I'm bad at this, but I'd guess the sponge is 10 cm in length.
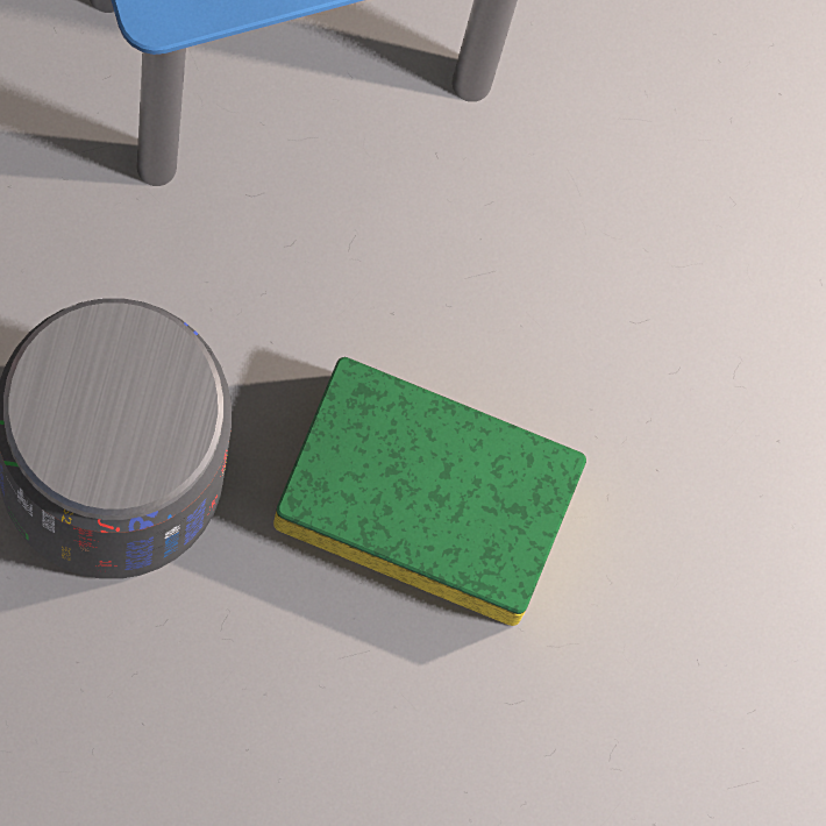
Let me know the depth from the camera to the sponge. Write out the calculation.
True size: about 9.9 cm
Opposite edges: (304, 441), (552, 541)
Size in the image = sqrt((552 - 304)^2 + (541 - 441)^2) = 267 px
Focal length: about 6320 px
Depth = focal length * true size / size in the image = 6320 * 9.9 / 267 = 234.3 cm
